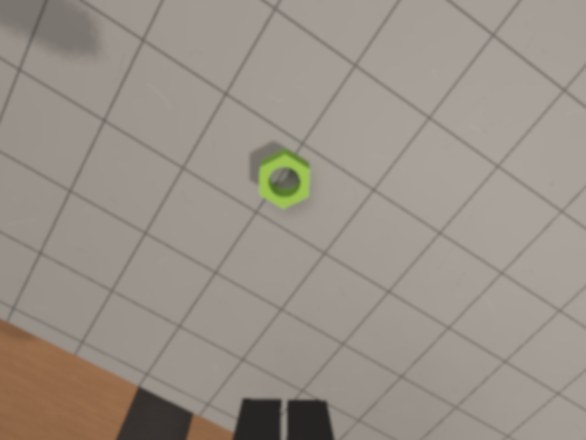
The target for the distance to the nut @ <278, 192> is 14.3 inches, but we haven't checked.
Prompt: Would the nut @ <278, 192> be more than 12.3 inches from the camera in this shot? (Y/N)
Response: N

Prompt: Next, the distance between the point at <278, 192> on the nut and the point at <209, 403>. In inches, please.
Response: 6.5 inches

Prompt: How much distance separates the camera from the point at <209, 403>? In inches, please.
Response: 13.2 inches

